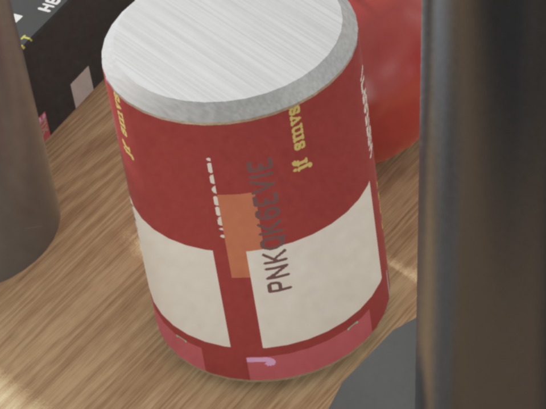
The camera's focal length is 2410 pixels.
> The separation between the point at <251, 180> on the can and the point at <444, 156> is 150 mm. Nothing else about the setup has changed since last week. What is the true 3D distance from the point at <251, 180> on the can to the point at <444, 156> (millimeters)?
150 mm
